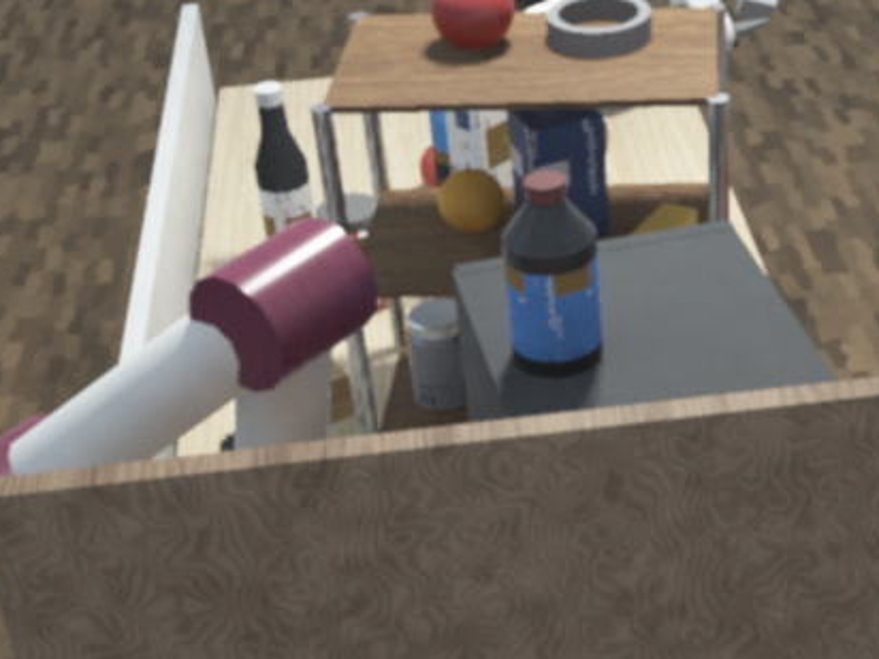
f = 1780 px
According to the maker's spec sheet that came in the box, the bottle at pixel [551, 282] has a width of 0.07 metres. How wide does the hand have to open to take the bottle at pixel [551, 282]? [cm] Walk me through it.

Real size ≈ 7.0 cm (from the question)
Answer: 7.0 cm
